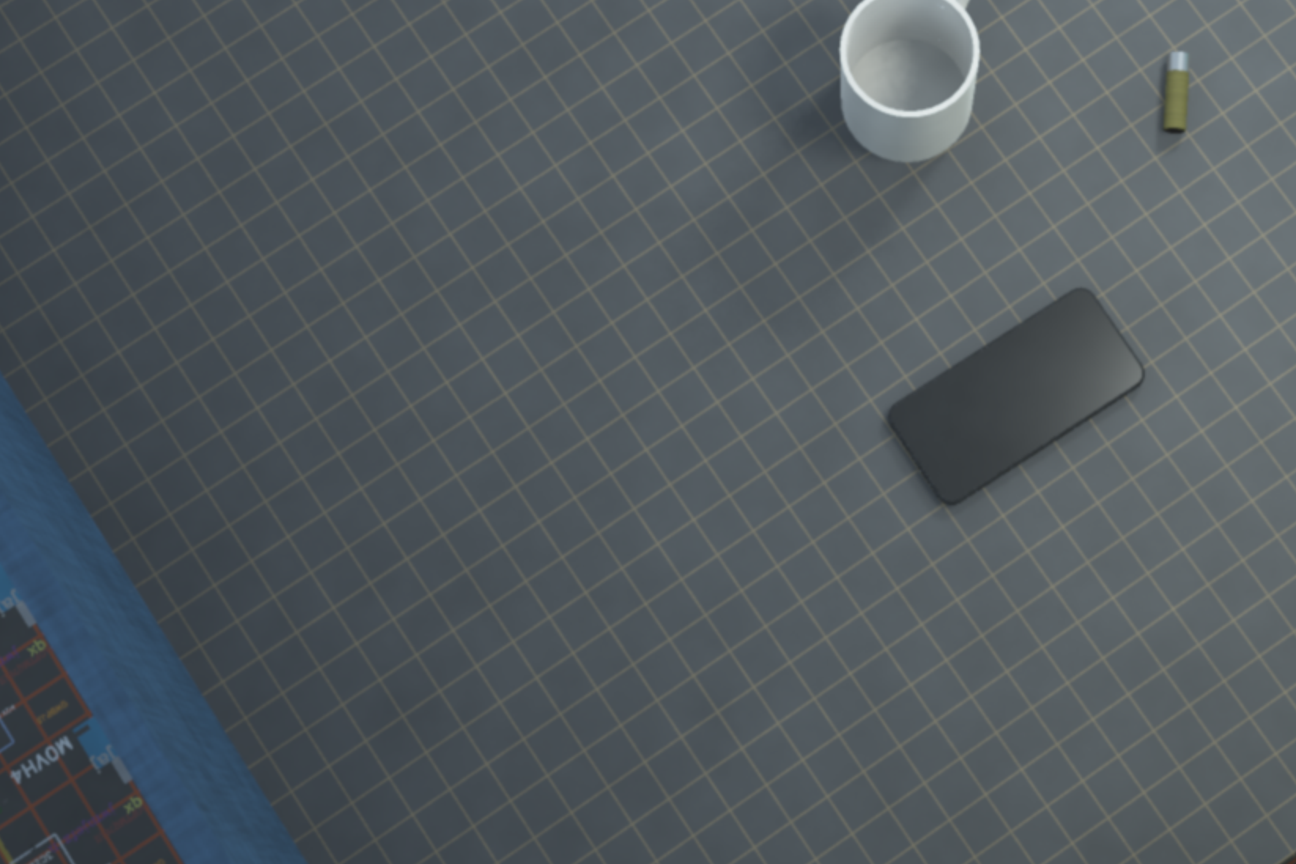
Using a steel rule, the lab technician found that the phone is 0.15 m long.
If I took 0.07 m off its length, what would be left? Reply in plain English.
It works out to 0.08 m.

